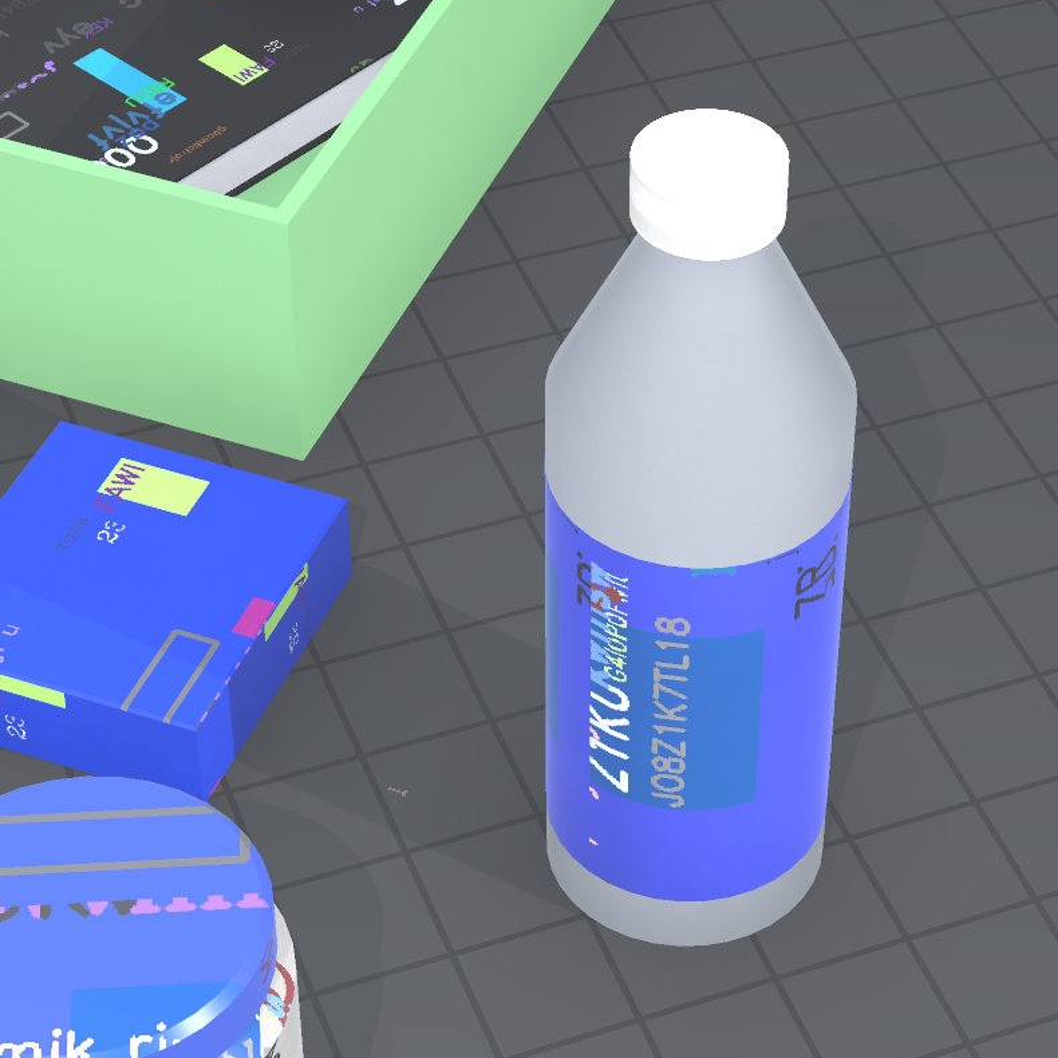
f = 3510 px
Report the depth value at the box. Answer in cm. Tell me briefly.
Approximately 80.3cm.
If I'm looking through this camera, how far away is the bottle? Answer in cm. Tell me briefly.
Estimated at 69cm.
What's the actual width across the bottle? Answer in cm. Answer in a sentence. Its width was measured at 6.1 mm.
6.1 mm can't be right. It looks like about 6.1cm.
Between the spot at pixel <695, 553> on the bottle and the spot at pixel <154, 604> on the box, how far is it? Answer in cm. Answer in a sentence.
It comes to 17.1cm.
